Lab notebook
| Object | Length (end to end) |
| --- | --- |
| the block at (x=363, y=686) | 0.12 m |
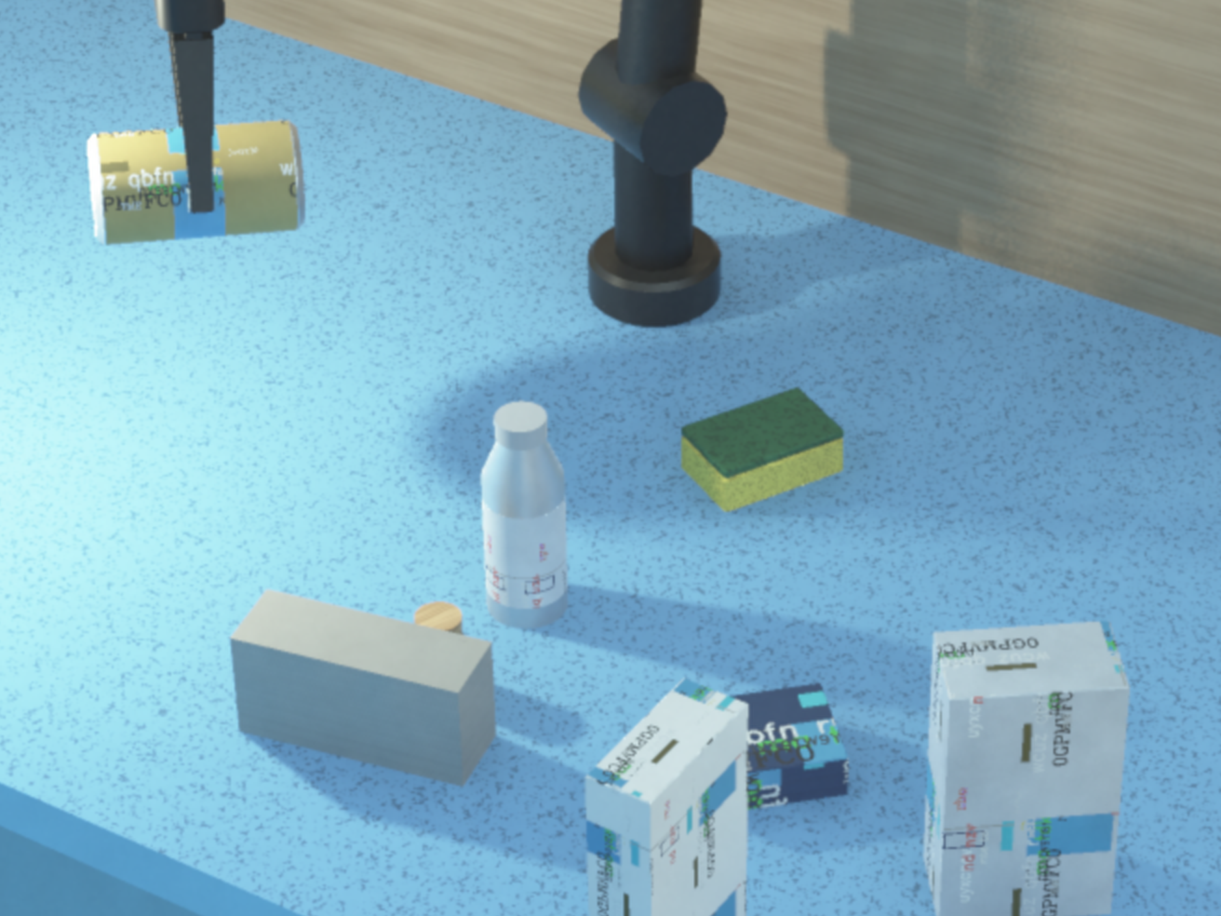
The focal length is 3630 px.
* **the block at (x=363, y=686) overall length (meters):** 0.12
